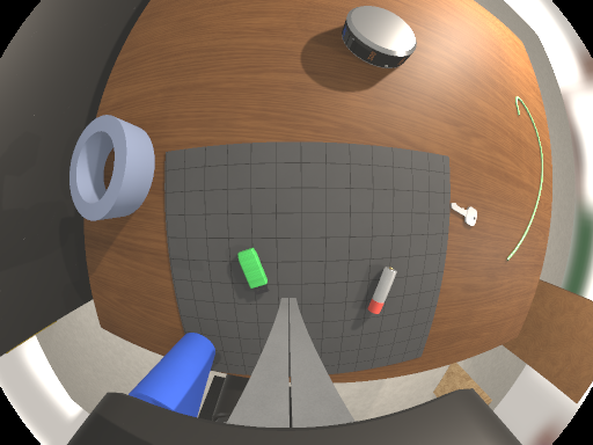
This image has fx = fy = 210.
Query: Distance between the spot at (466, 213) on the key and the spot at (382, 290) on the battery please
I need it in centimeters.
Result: 14.7
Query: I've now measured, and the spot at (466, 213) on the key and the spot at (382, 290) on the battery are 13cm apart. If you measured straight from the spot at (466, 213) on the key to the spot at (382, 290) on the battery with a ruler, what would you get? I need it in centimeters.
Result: 13
